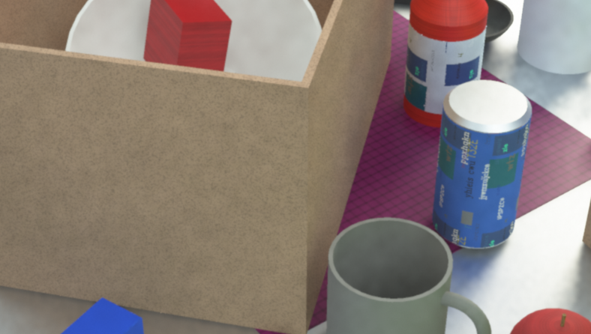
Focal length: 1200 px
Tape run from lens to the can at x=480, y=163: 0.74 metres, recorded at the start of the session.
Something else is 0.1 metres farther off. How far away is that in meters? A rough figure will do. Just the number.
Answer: 0.84
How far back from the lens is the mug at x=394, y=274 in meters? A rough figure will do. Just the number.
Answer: 0.73
